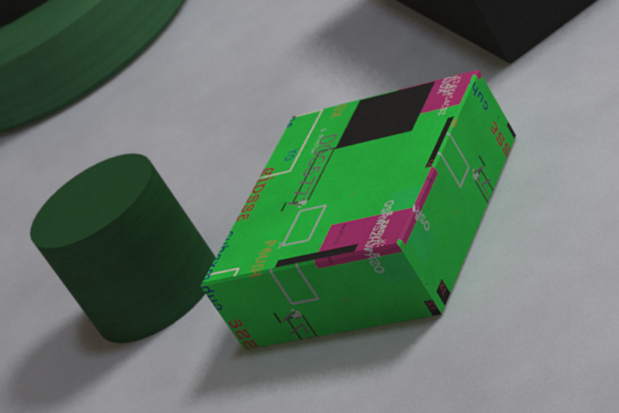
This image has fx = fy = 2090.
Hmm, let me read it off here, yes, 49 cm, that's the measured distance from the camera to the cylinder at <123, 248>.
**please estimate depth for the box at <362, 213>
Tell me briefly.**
Depth: 45.3 cm.

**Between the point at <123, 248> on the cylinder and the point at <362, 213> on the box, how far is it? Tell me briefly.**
I get 6.7 cm.

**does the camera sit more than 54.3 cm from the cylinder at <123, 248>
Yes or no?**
no

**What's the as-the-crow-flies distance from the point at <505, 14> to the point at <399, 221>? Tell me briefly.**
9 cm

